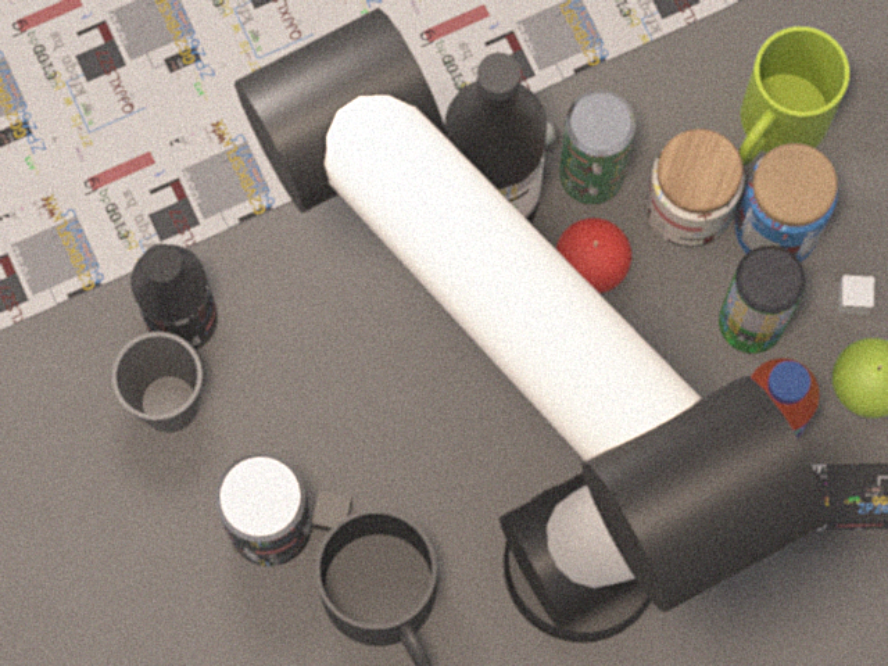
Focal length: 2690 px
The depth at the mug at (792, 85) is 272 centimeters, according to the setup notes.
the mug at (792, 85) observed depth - 272 centimeters
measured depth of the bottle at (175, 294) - 250 centimeters
